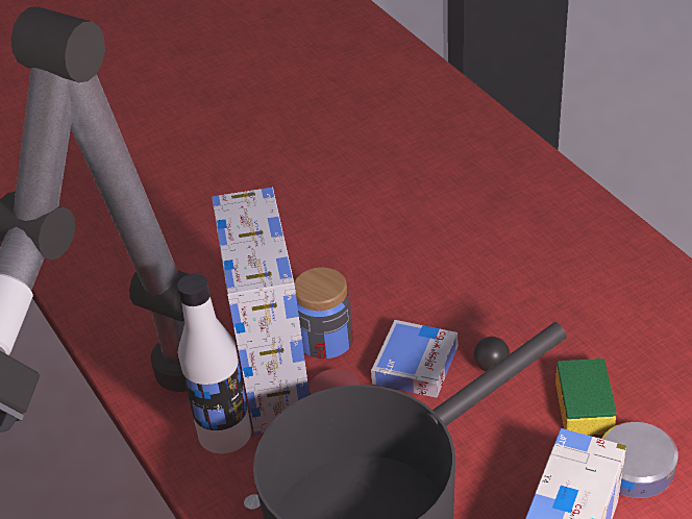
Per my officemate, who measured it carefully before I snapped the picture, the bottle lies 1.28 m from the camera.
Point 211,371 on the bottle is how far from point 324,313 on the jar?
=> 0.19 m
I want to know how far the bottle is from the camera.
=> 1.28 m
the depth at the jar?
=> 1.42 m
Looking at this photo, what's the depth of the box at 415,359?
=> 1.44 m
